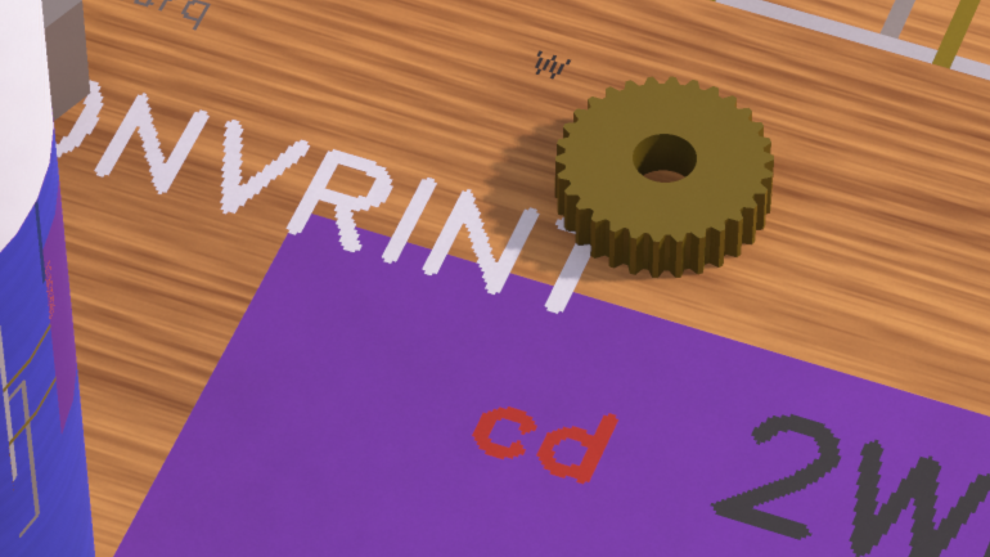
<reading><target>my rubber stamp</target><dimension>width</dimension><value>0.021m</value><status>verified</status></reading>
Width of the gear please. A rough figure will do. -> 0.04m.
